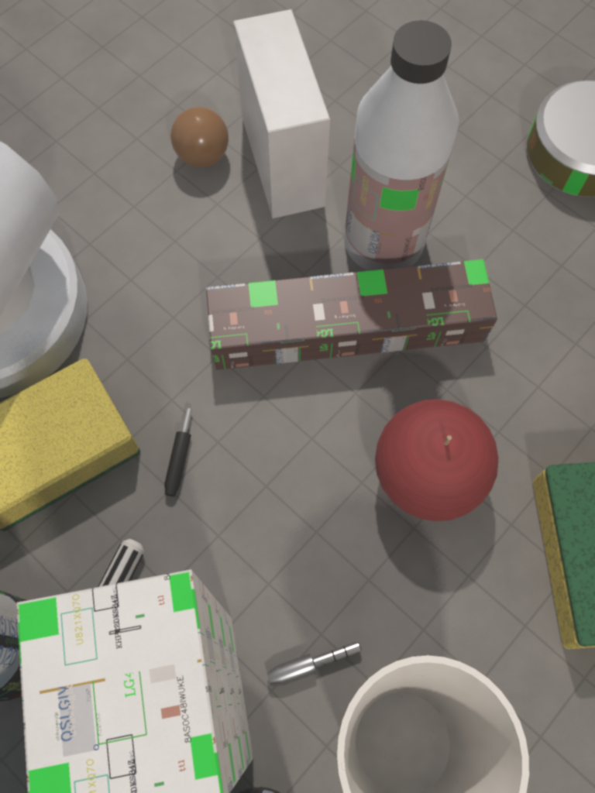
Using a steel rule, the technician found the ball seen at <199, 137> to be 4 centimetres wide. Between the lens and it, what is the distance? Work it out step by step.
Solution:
Real size ≈ 4.0 cm (as stated)
Edges: (170, 137), (228, 137)
Apparent size = 228 − 170 = 58 px
Focal length ≈ 780 px
Distance from the camera = focal length × real size ÷ apparent size = 780 × 4.0 ÷ 58 = 53.8 cm
